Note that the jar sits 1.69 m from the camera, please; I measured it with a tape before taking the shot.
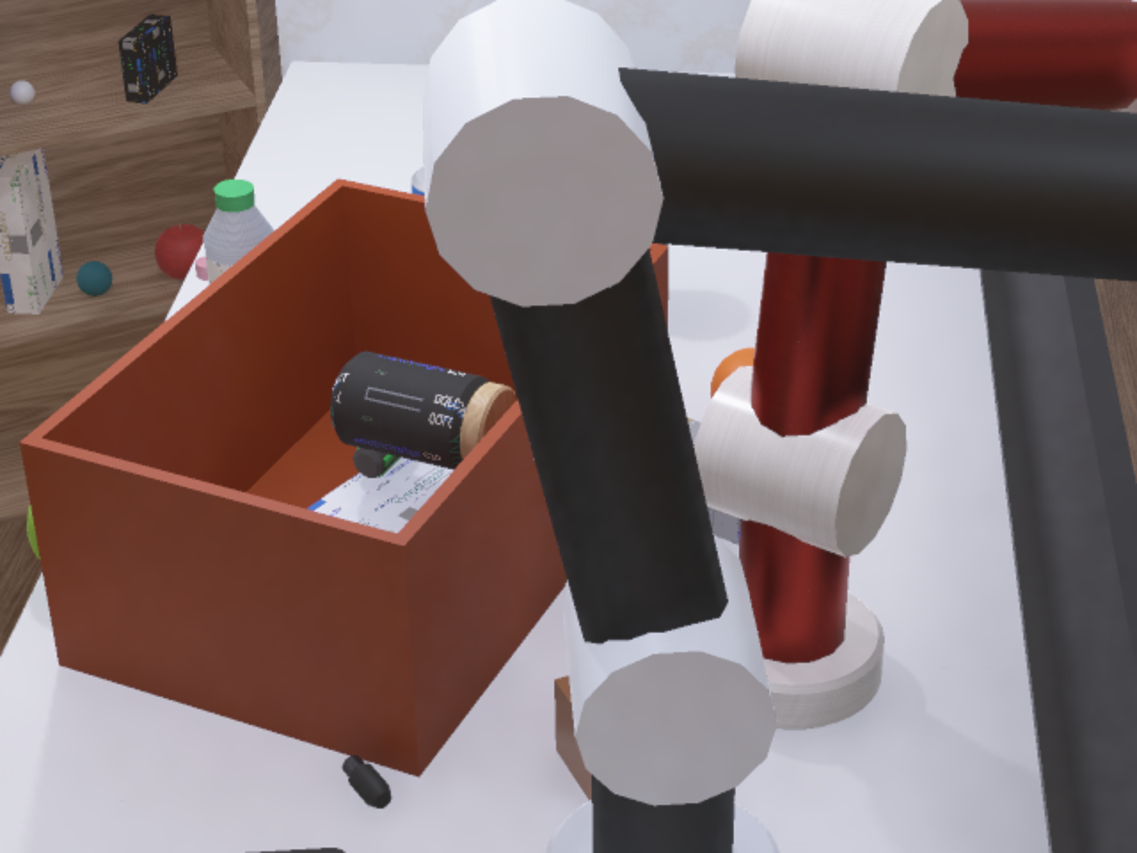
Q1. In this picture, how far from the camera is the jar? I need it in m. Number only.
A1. 1.69

